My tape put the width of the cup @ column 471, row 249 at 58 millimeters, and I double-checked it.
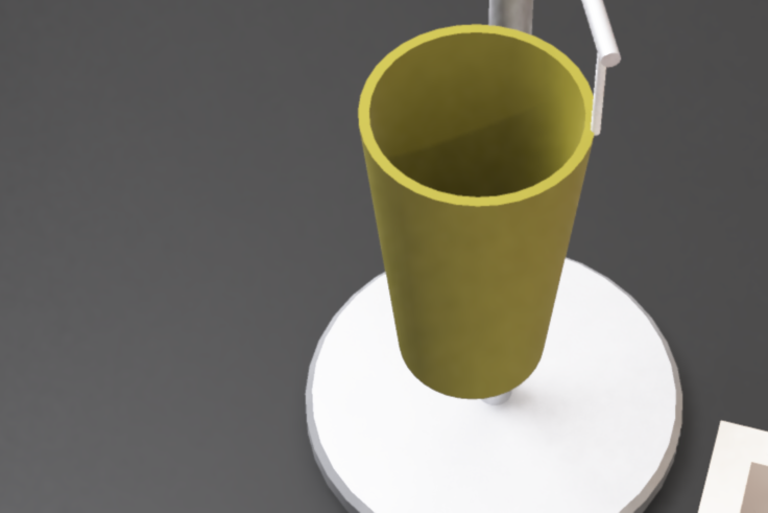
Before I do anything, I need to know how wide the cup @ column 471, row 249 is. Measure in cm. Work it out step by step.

Actual size = 5.8 cm (from the question)
Answer: 5.8 cm
